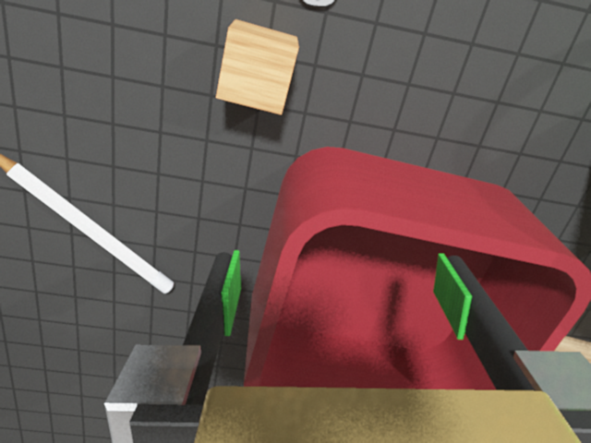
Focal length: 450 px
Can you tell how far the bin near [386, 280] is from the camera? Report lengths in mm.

approx. 268 mm

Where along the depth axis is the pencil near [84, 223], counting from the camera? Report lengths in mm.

approx. 238 mm

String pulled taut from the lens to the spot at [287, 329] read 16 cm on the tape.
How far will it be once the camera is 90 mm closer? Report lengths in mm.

70 mm

